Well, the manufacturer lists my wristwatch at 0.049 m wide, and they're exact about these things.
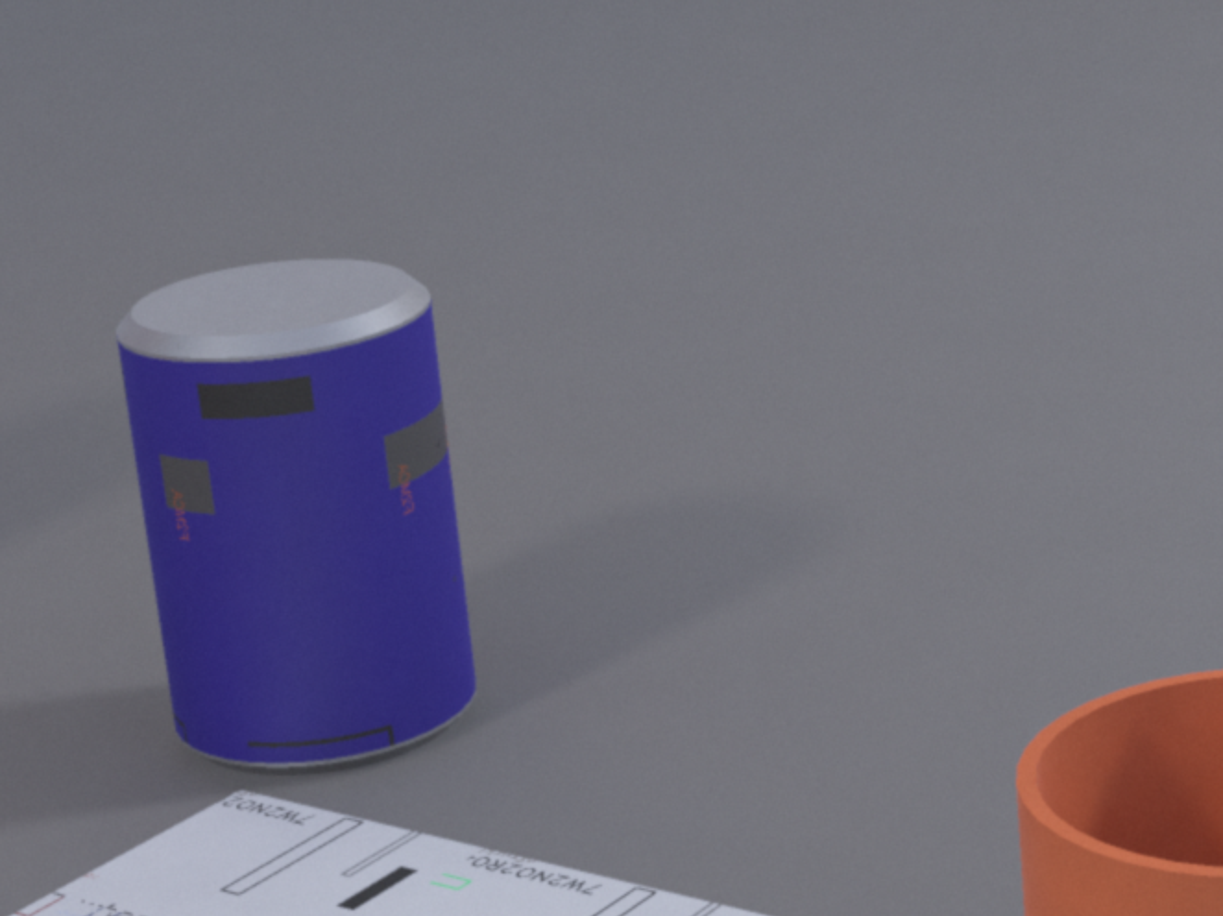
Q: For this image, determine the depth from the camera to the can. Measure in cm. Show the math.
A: Actual size ≈ 7.2 cm
Edge pixels: (148, 539), (454, 494)
Apparent size = √((454 - 148)² + (539 - 494)²) = 309 px
Focal length ≈ 3210 px
Distance from the camera = focal length × actual size / apparent size = 3210 × 7.2 / 309 = 74.8 cm
